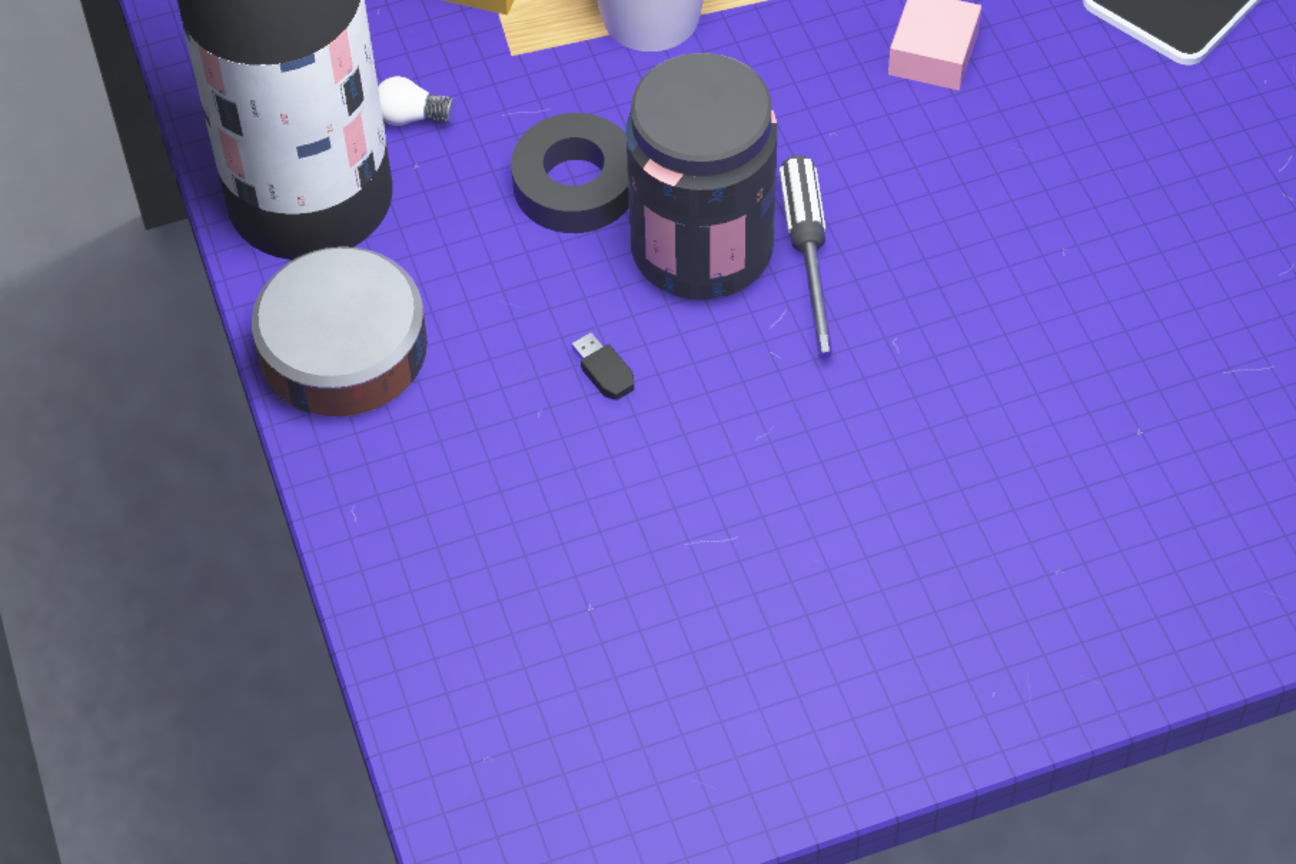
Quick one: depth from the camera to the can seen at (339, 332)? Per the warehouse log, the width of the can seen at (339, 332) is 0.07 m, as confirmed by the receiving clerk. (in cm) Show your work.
True span ≈ 7.0 cm (your figure)
Edges: (258, 352), (422, 311)
Span in pixels = √((422 − 258)² + (352 − 311)²) = 169 px
Focal length ≈ 2690 px
Depth = focal length × true span / span in pixels = 2690 × 7.0 / 169 = 111.4 cm
